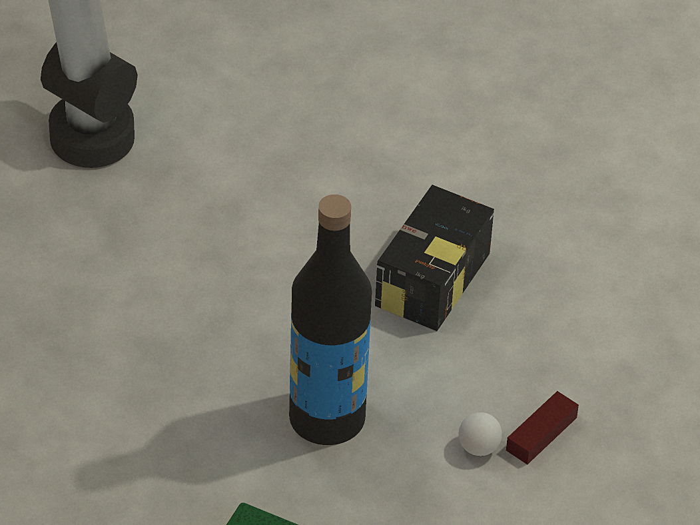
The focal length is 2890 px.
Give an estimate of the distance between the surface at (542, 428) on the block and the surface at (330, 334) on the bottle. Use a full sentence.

The Euclidean distance from the surface at (542, 428) on the block to the surface at (330, 334) on the bottle measures 26 cm.

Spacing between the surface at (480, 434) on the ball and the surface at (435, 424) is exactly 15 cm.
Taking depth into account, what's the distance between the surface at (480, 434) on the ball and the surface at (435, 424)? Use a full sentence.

In the real scene, the surface at (480, 434) on the ball and the surface at (435, 424) are separated by 15 cm, point to point.

